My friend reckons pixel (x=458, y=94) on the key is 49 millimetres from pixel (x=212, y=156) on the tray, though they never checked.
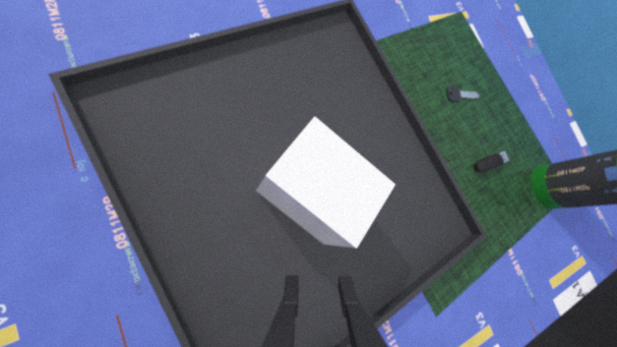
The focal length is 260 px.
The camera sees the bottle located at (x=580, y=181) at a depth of 273 millimetres.
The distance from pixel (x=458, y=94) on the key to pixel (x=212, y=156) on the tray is 281 millimetres.
